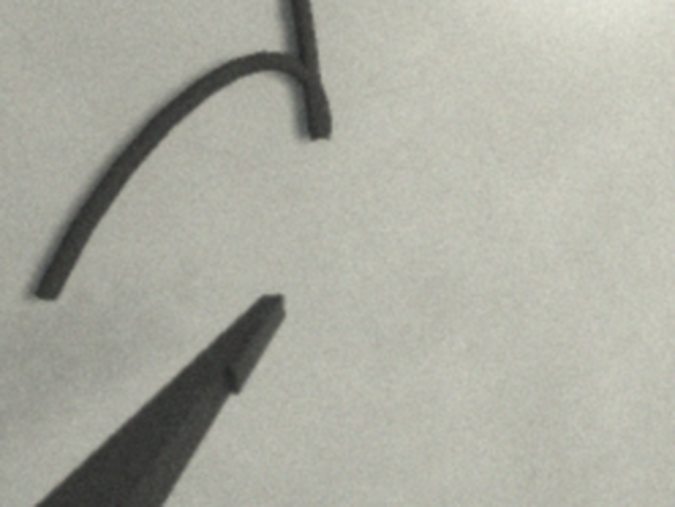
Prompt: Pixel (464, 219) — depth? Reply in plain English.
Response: Depth: 0.251 meters.

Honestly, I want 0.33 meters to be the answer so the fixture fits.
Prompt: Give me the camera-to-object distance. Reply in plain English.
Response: 0.251 meters, roughly.

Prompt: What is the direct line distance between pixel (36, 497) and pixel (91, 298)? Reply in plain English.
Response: ~0.083 meters

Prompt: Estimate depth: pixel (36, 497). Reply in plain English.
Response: It's about 0.261 meters away.

